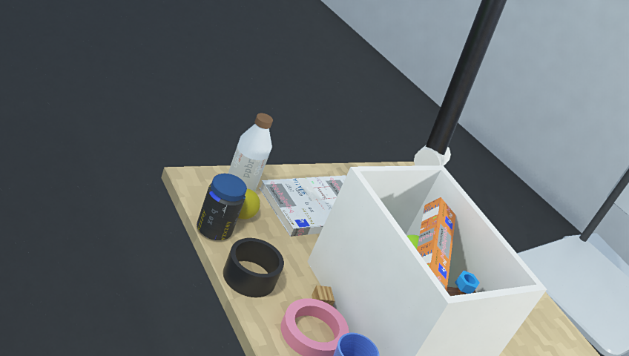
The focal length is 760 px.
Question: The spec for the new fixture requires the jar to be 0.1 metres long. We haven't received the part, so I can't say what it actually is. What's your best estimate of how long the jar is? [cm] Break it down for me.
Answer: Depth: about 130.2 cm
Endpoints: (211, 239), (232, 175)
Span in the image = sqrt((232 - 211)^2 + (239 - 175)^2) = 67 px
True span = depth * span in the image / focal length = 130.2 * 67 / 760 = 11.5 cm
